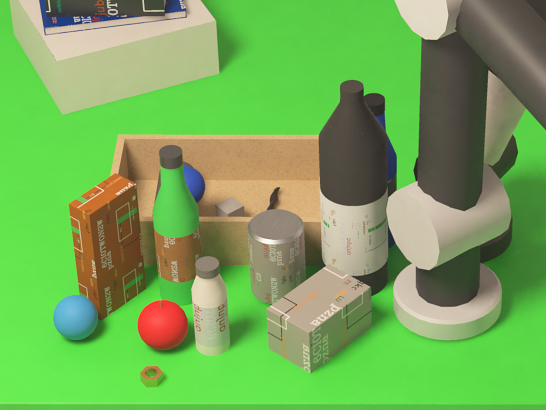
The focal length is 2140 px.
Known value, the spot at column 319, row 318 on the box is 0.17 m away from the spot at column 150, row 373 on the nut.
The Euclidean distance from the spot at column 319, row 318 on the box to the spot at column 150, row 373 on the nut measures 0.17 m.
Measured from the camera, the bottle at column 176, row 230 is 2.06 m away.
